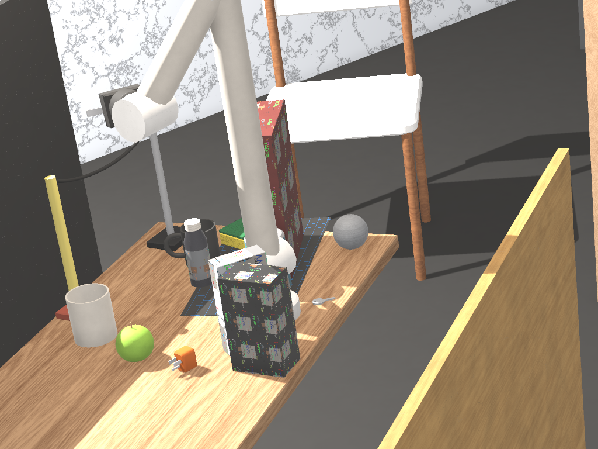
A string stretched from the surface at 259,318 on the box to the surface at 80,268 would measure 0.84 m.
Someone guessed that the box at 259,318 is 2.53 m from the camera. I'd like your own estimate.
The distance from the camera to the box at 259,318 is 2.33 m.
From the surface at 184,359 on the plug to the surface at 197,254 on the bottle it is 0.32 m.
